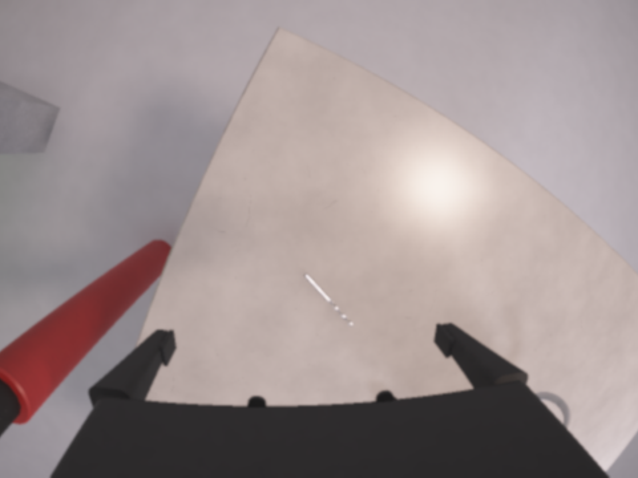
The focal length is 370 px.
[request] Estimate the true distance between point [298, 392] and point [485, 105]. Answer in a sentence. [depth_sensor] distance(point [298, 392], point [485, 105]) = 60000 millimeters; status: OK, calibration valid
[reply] It looks closer to 972 millimeters, so I'd double-check that 60000 millimeters.
